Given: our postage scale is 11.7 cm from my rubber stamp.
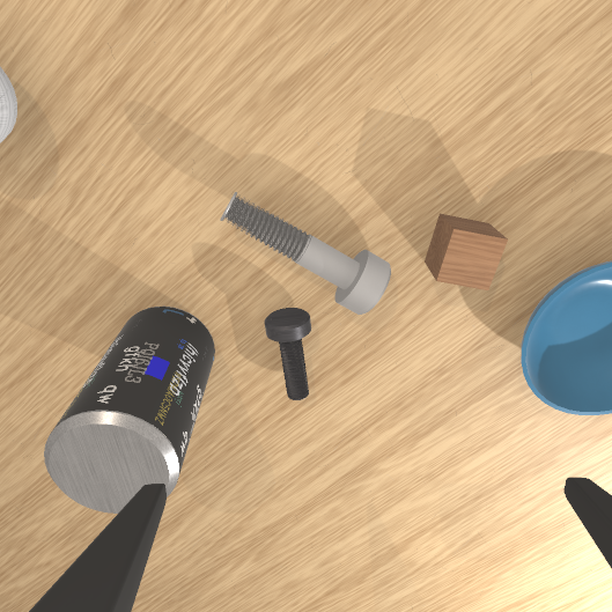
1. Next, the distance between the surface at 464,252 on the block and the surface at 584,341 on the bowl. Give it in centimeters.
Approximately 13.3 cm
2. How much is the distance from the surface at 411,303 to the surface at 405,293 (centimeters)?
Approximately 0.9 cm
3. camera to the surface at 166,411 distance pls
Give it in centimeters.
Approximately 25.6 cm
